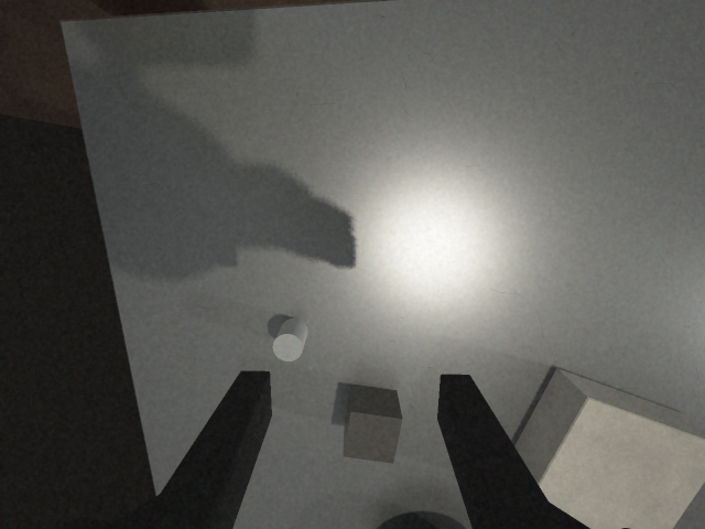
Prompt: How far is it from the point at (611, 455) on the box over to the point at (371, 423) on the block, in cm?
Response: 15.3 cm.

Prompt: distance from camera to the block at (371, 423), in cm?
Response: 24 cm.

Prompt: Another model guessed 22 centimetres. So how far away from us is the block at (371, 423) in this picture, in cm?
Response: 24 cm.

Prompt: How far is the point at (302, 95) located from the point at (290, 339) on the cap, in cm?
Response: 14.8 cm.

